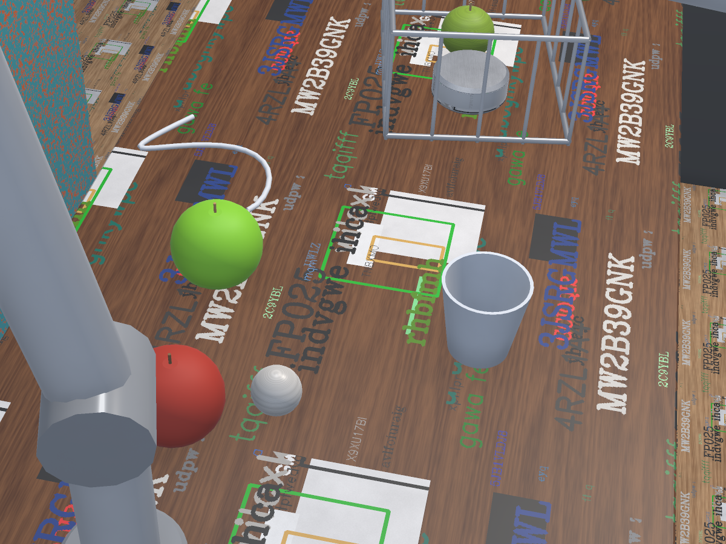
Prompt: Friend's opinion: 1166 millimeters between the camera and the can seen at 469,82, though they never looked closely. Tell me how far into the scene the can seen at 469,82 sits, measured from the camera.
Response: 1341 millimeters

